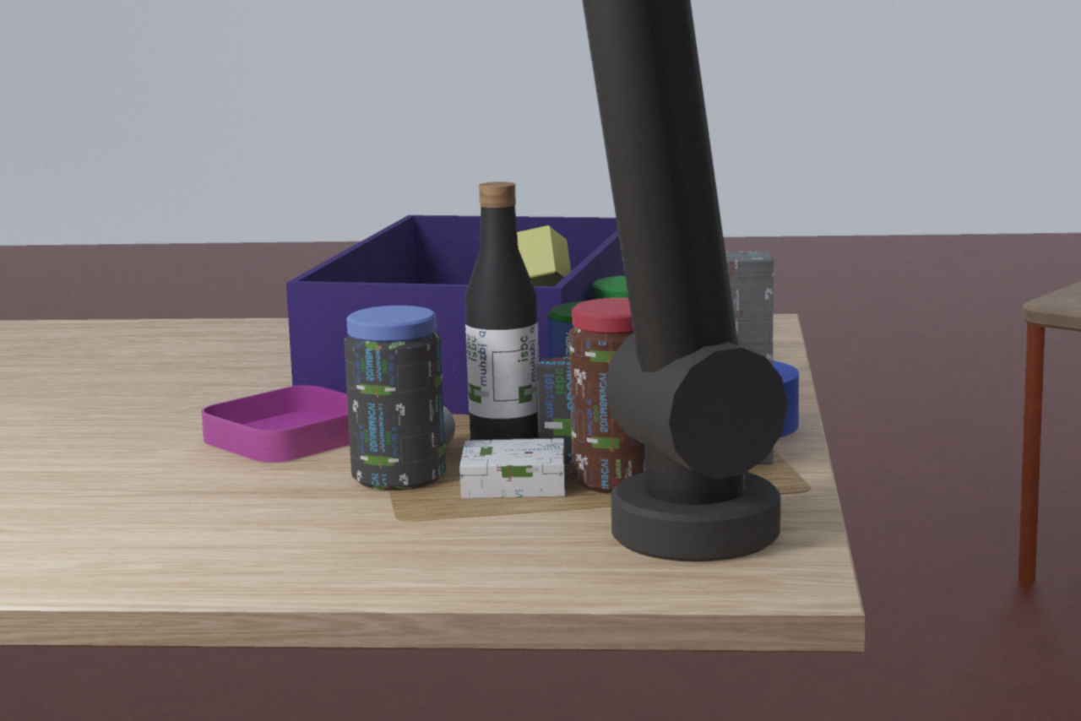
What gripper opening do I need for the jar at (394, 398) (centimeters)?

Around 8 cm across.

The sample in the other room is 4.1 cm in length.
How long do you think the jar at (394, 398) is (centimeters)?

I make the jar at (394, 398) about 15 cm.

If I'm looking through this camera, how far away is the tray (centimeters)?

Looks like 172 cm.

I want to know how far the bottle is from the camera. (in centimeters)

Somewhere near 153 cm.

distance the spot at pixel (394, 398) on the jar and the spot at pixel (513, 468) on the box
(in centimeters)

They're about 11 cm apart.

